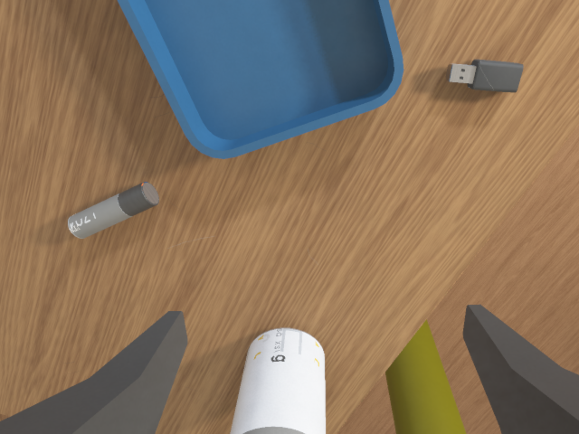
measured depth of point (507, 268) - 48 inches
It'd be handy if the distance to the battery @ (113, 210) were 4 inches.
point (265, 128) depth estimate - 9 inches
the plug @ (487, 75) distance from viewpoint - 8 inches
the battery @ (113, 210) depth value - 9 inches
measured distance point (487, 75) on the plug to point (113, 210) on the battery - 8 inches
